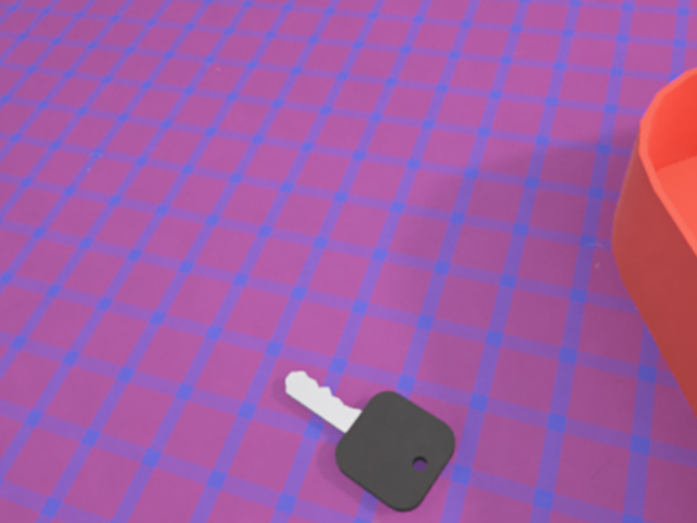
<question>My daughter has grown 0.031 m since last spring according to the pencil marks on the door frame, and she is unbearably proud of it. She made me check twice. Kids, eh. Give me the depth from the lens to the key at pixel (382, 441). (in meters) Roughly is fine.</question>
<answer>0.2</answer>
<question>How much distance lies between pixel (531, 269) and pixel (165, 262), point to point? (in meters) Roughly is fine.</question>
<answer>0.13</answer>
